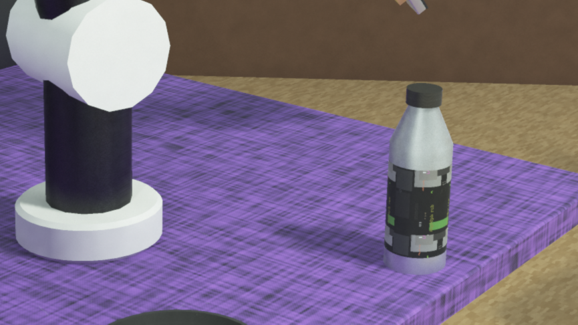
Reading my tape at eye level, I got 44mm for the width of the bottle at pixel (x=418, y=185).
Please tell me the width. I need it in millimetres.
44mm.
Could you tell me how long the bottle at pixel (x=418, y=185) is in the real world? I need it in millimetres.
137mm.
